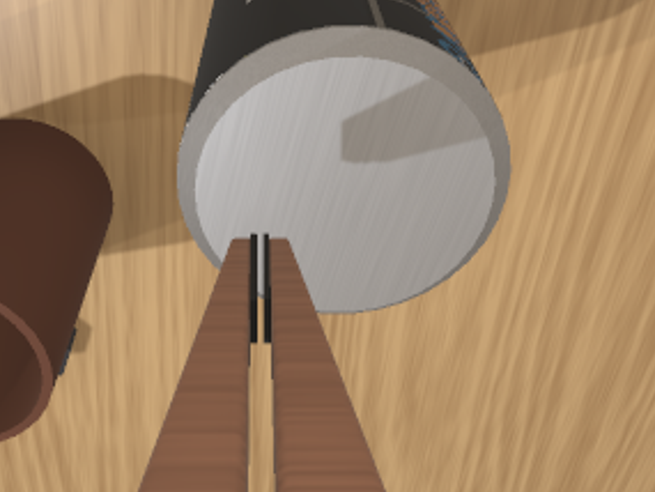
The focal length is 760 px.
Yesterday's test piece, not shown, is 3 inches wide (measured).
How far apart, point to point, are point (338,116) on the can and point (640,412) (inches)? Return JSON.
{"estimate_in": 11.3}

